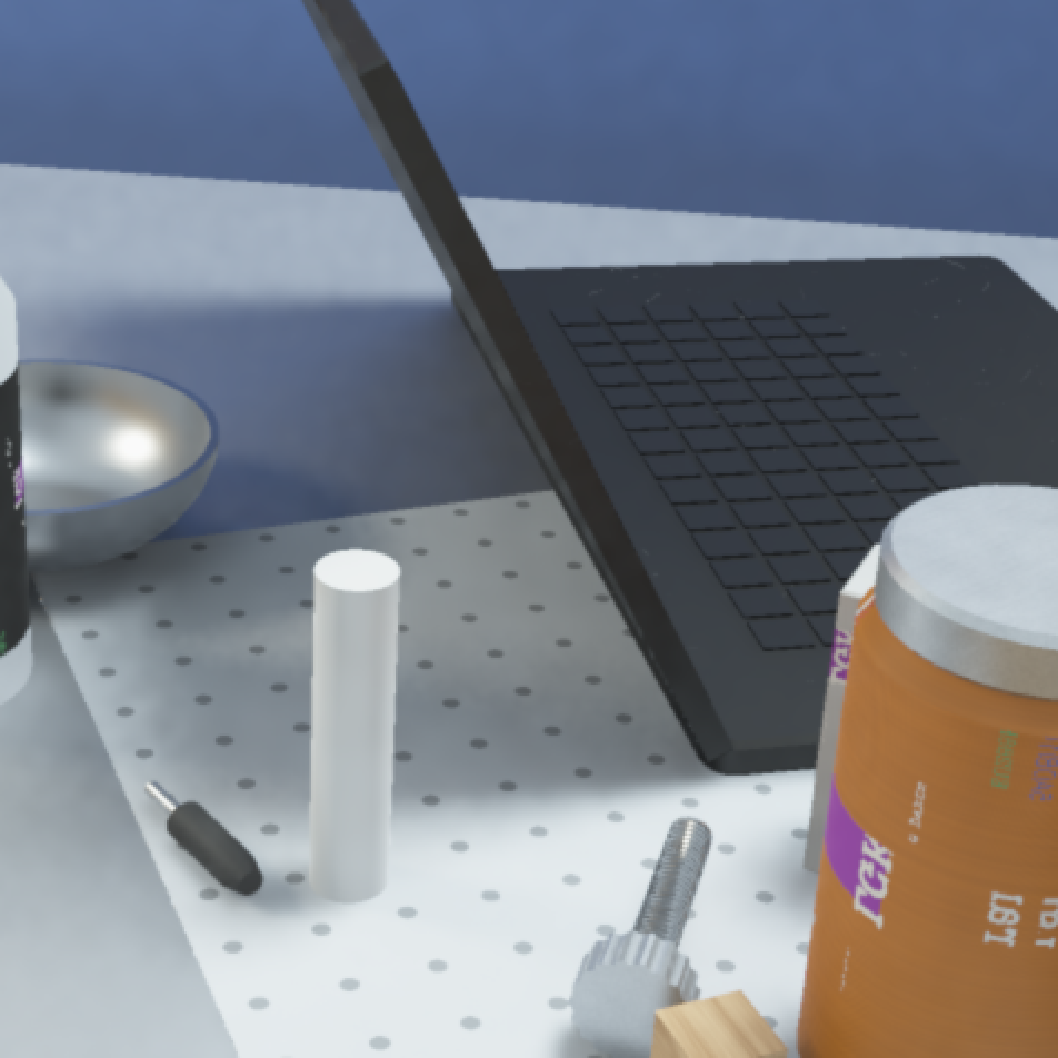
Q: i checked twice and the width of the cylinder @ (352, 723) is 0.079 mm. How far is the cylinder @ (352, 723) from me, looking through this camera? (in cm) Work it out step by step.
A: 0.079 mm can't be right, so I'll go by the picture.
Real span ≈ 1.9 cm
Endpoints: (311, 726), (391, 727)
Apparent span = sqrt((391 - 311)^2 + (727 - 726)^2) = 80 px
Focal length ≈ 2320 px
Depth = focal length * real span / apparent span = 2320 * 1.9 / 80 = 55.1 cm
